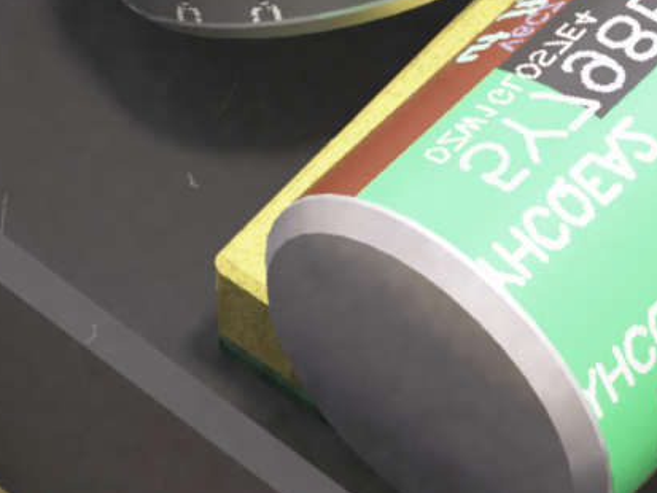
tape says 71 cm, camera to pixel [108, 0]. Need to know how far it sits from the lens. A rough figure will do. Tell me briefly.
The depth is 71 cm.
